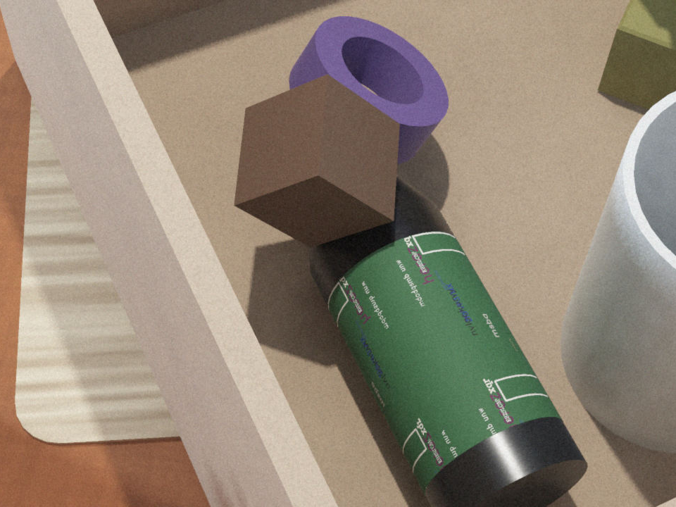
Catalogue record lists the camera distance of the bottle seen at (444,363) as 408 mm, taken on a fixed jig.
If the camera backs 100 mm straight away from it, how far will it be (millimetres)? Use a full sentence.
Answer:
Going by the figure you gave, it's 508 mm.
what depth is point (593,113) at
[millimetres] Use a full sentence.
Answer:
Seen from the camera, point (593,113) lies at a depth of 515 mm.
